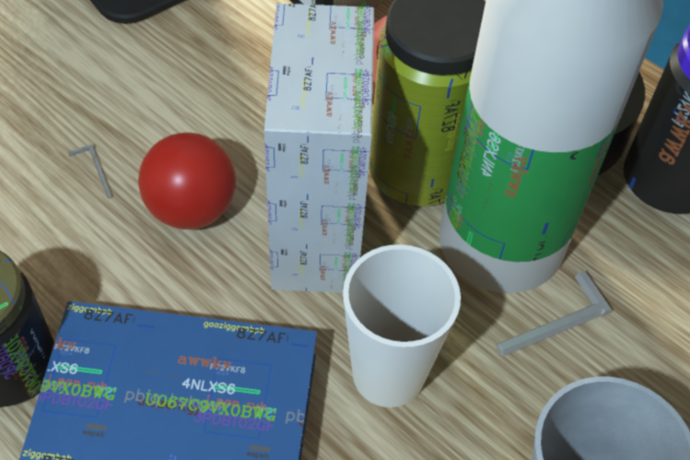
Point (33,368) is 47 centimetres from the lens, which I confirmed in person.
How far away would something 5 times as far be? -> It works out to 235 centimetres.
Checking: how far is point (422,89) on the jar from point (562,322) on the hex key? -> Straight line: 13.9 centimetres.
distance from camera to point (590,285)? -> It's 52.9 centimetres away.
